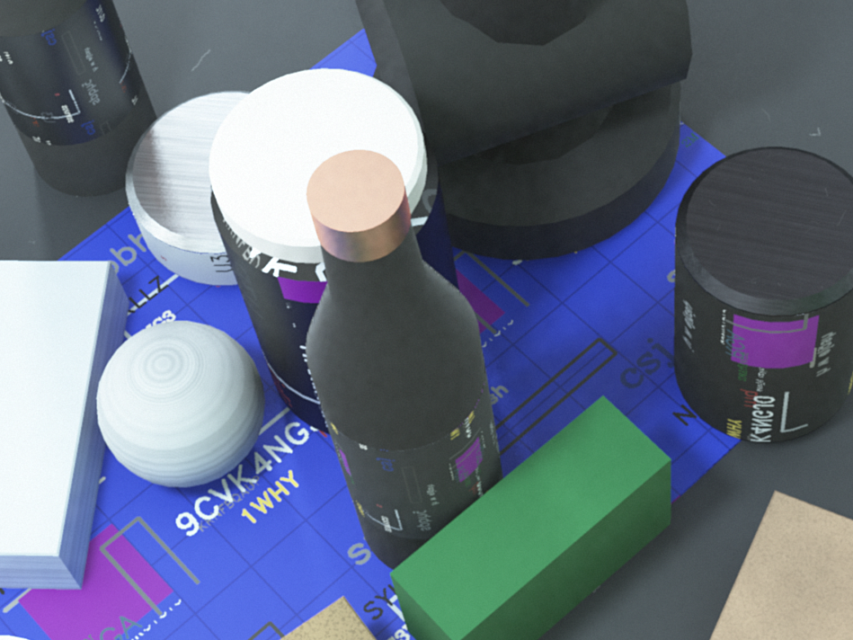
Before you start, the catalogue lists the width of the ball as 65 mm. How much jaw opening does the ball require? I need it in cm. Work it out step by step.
Real size ≈ 6.5 cm (as stated)
There's nothing to calculate: the width is 6.5 cm.
